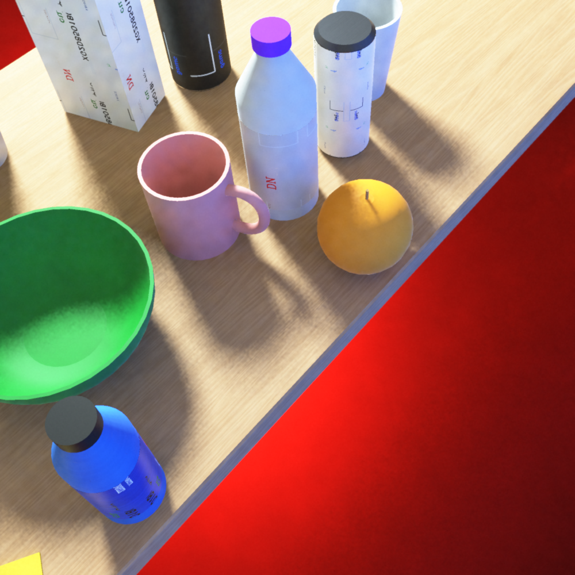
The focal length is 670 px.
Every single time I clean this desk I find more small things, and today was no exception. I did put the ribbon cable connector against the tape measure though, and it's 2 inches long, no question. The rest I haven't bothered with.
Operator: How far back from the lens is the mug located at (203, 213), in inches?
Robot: 21.9 inches
